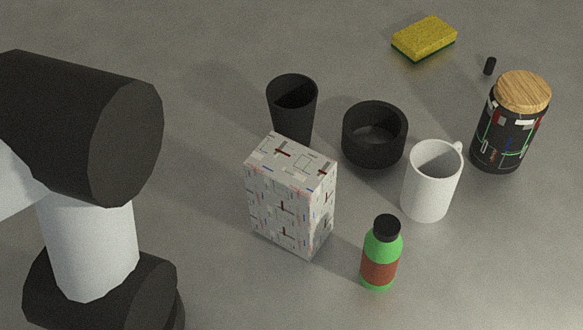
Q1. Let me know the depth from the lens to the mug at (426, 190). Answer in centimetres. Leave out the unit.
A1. 67.9

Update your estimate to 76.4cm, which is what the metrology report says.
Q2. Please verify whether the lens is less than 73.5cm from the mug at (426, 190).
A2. no

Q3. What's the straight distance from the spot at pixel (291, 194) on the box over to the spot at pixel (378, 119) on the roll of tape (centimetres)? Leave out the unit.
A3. 31.6

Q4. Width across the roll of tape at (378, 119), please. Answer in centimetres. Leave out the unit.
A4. 10.2

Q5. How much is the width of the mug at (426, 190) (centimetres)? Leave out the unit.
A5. 7.1

